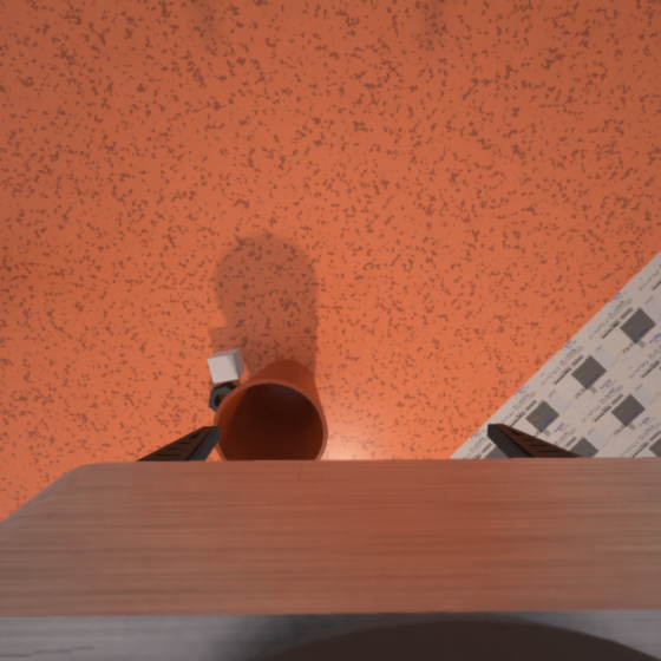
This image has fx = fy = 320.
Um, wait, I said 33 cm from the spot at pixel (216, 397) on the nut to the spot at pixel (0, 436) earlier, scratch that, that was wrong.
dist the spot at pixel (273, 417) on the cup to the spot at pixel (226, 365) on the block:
6.4 cm
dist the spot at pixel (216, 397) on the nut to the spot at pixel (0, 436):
21.5 cm
